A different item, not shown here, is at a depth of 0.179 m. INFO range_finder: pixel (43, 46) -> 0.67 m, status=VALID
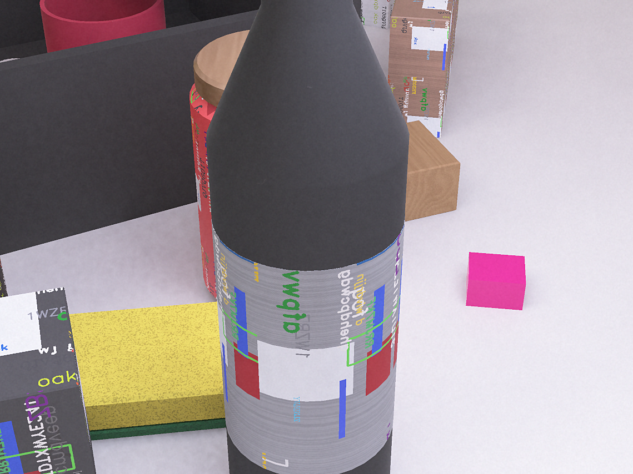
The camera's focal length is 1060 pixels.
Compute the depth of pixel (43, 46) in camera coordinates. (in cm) 67 cm.
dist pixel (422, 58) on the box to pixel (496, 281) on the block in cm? I get 15.3 cm.
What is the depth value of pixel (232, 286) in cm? The depth is 30.9 cm.
